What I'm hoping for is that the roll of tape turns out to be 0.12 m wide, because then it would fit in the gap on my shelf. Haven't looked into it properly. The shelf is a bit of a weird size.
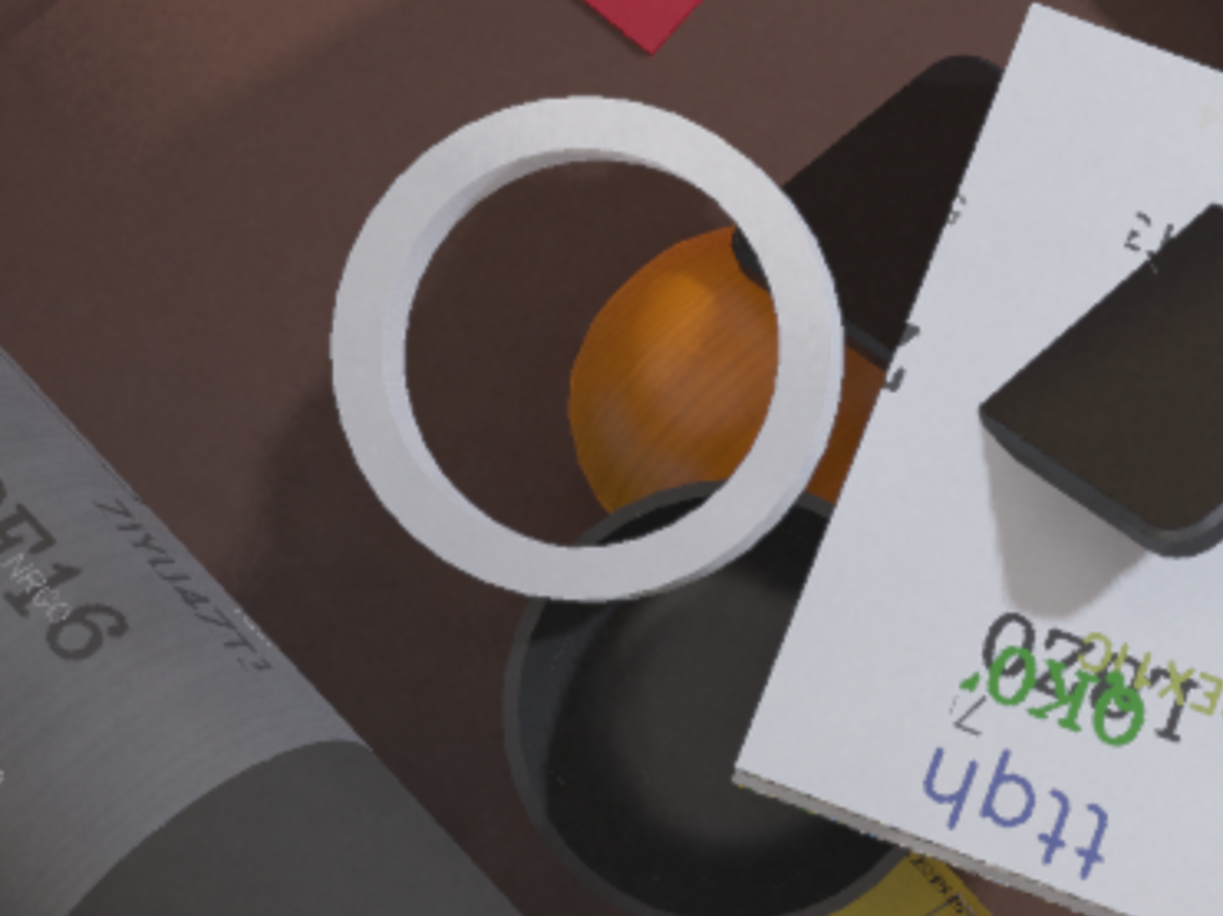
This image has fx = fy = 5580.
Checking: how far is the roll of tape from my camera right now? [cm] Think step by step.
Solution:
True size ≈ 9.6 cm
Edges: (361, 239), (812, 464)
Size in pixels = √((812 - 361)² + (464 - 239)²) = 504 px
Depth = focal length · true size / size in pixels = 5580 · 9.6 / 504 = 106.3 cm
